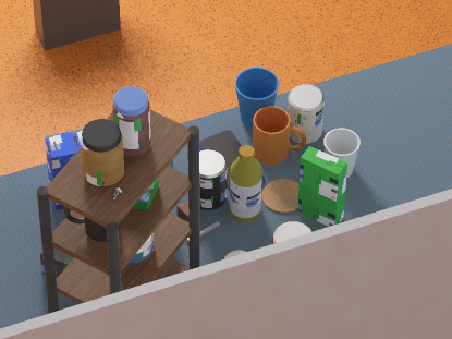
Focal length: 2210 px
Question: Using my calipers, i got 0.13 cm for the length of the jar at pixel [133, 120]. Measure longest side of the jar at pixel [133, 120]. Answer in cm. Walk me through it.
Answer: 0.13 cm can't be right, so I'll go by the picture.
Distance from the camera ≈ 395.6 cm
Edges: (130, 86), (132, 156)
Apparent span = sqrt((132 - 130)^2 + (156 - 86)^2) = 70 px
Actual span = distance from the camera * apparent span / focal length = 395.6 * 70 / 2210 = 12.5 cm
